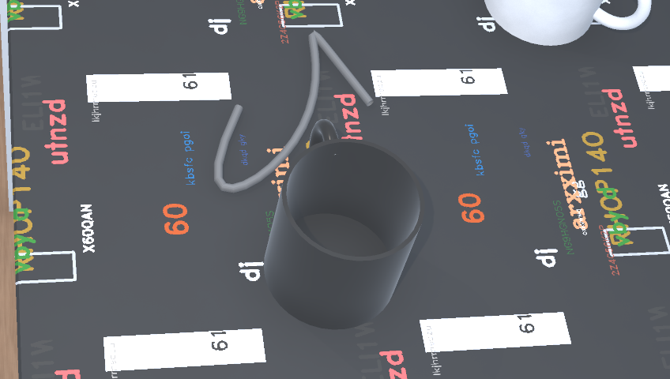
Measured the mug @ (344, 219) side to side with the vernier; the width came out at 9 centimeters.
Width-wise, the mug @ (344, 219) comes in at 9 centimeters.
